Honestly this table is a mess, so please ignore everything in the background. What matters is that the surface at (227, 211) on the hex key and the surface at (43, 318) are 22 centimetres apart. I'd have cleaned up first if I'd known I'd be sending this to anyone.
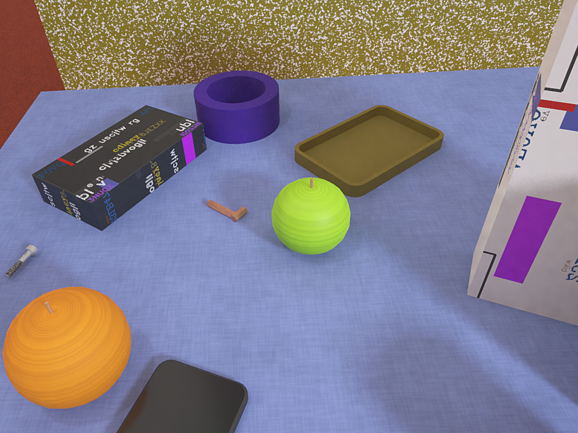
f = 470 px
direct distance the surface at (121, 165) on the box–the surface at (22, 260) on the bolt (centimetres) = 13.4
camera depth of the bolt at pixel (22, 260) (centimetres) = 43.4
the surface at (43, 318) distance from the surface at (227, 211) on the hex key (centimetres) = 22
